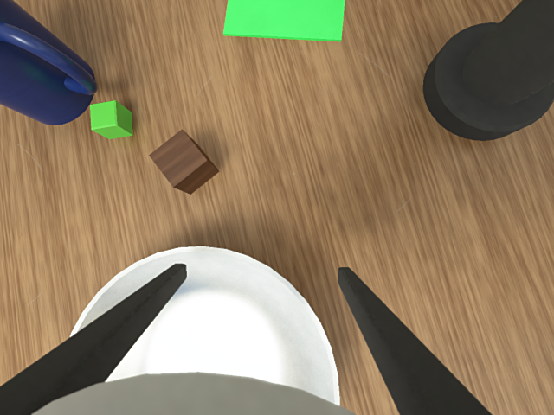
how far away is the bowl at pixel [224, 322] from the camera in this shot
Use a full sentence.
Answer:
Measured from the camera, the bowl at pixel [224, 322] is 0.19 m away.
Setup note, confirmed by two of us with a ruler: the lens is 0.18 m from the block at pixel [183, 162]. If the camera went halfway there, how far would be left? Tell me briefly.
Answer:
That comes to 0.09 m.
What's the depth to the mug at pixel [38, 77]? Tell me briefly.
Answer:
The depth of the mug at pixel [38, 77] is 0.181 m.
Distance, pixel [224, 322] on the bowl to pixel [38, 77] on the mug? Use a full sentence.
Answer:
The Euclidean distance from pixel [224, 322] on the bowl to pixel [38, 77] on the mug measures 0.231 m.
